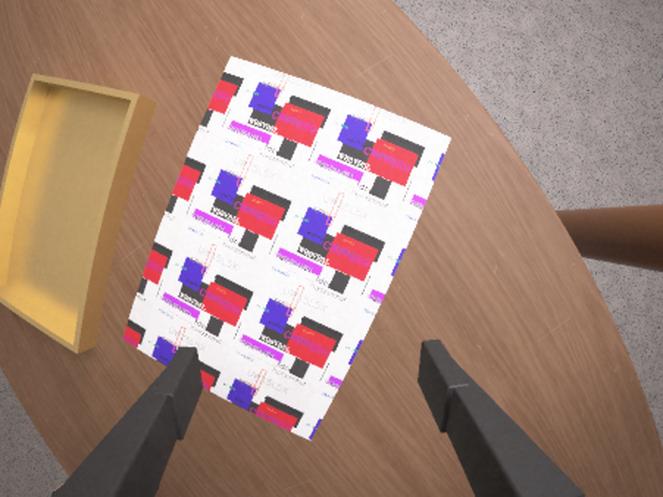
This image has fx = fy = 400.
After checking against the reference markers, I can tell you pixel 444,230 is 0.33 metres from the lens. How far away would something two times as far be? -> That would be 0.66 metres.
